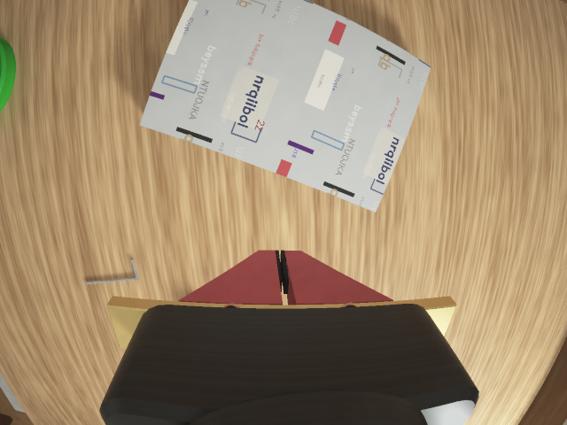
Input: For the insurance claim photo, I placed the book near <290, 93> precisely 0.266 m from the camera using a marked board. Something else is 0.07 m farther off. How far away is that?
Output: 0.336 m.
